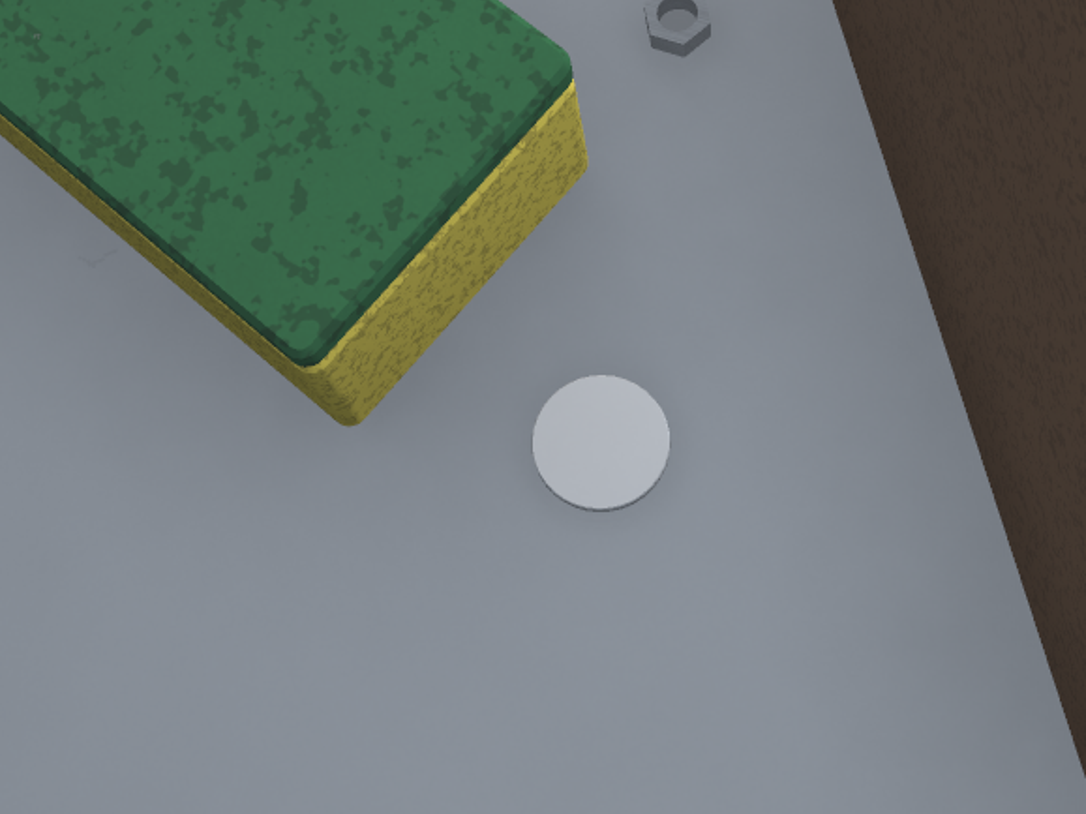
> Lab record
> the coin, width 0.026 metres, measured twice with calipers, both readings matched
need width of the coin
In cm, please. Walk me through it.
Actual span ≈ 2.6 cm (as stated)
There's nothing to calculate: the width is 2.6 cm.
